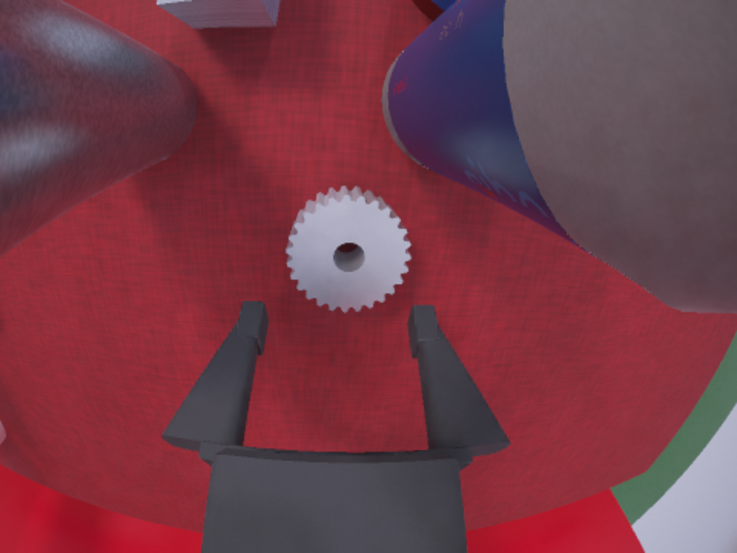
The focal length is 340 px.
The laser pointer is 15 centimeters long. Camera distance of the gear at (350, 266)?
14 centimeters
